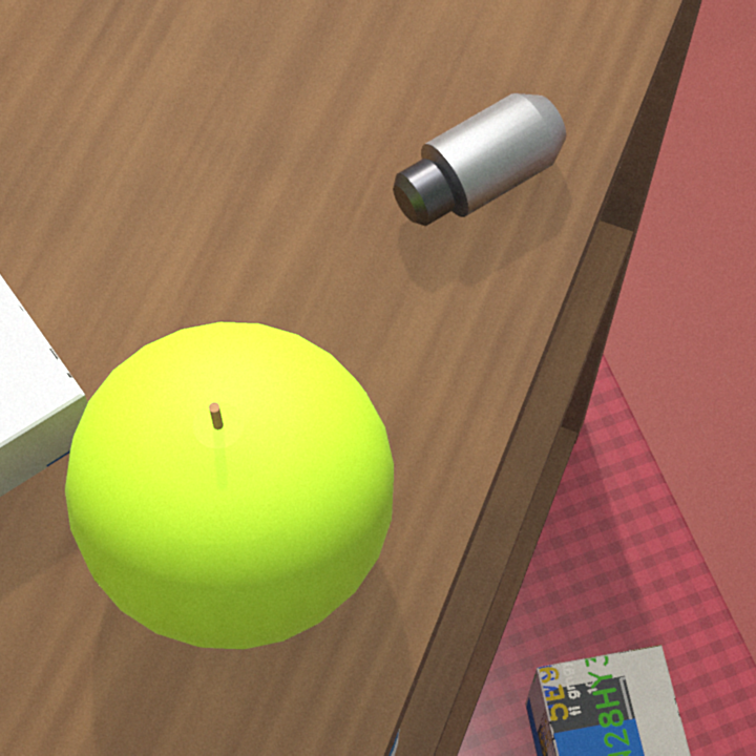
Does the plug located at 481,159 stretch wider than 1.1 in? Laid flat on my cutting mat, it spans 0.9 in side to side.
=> no
